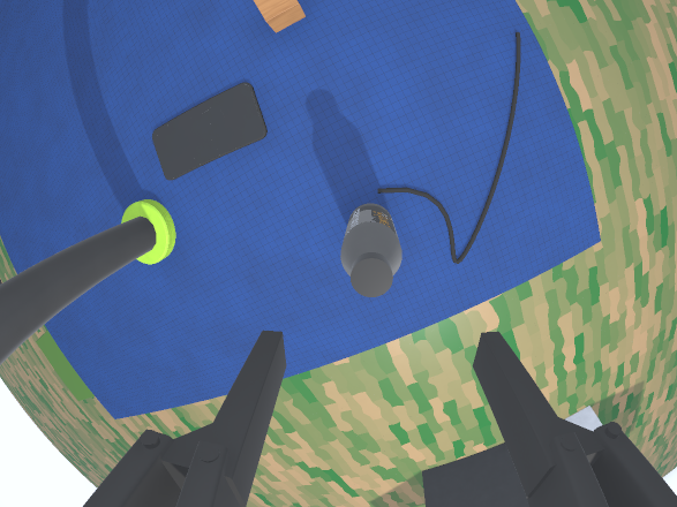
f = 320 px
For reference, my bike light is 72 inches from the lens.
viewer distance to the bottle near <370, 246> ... 9.4 inches.
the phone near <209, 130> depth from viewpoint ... 13.4 inches.
